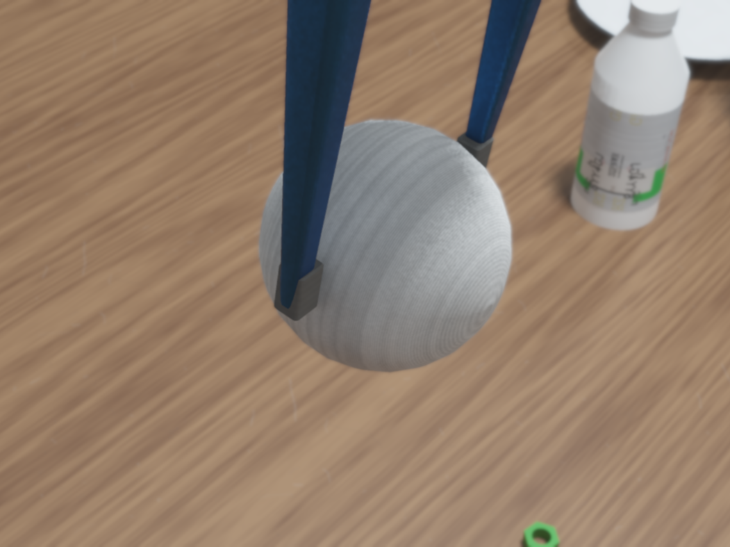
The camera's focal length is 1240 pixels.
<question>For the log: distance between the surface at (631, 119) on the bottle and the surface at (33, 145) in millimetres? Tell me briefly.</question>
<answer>Estimated: 415 mm.</answer>
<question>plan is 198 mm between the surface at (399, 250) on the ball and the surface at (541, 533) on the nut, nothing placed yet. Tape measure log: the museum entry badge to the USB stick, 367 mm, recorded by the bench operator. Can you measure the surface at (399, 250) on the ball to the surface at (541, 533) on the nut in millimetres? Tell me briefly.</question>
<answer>Around 374 mm.</answer>
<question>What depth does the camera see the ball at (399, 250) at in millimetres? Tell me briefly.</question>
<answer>Looks like 296 mm.</answer>
